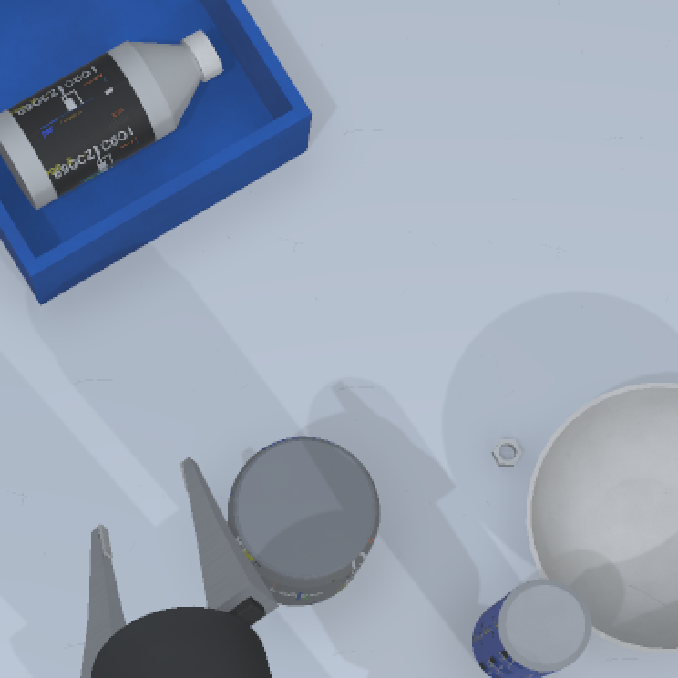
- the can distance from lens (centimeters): 121
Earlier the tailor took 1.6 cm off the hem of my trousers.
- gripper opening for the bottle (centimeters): 6
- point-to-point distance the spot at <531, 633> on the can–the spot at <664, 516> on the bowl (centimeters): 19
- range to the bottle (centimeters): 132
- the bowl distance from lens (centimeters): 135
